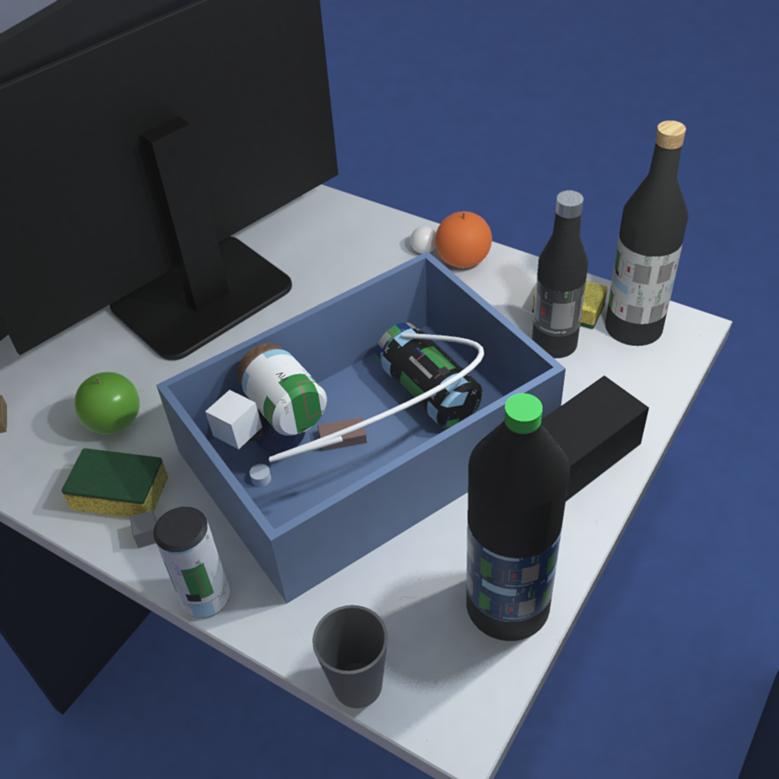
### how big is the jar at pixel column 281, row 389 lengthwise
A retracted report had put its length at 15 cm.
11.2 cm

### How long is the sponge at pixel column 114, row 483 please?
10.7 cm

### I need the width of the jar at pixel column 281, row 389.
6.7 cm

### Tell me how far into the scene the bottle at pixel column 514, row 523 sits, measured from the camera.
82 cm

